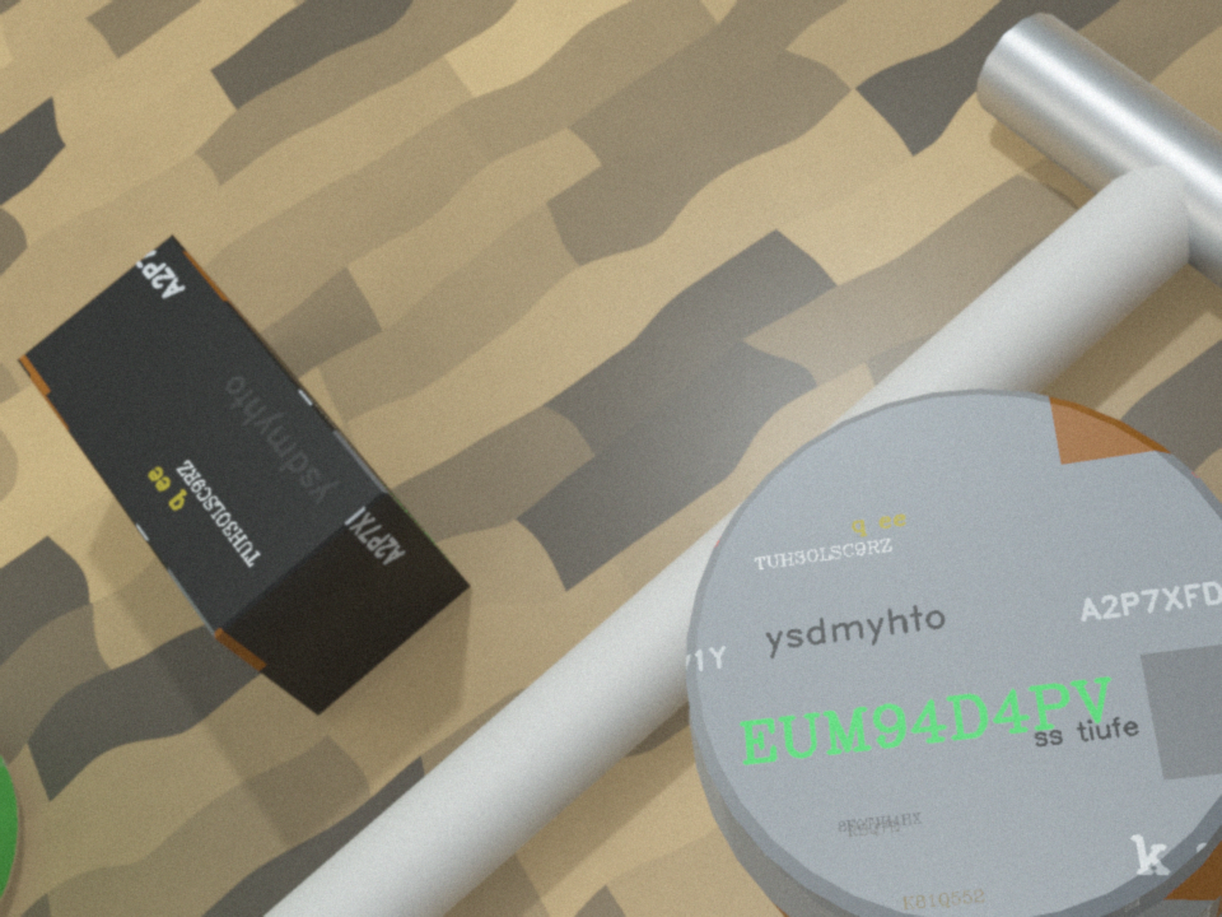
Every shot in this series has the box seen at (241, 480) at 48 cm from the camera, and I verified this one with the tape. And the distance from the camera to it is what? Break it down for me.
Depth ~ 48.0 cm (your figure)
So the depth is 48.0 cm.
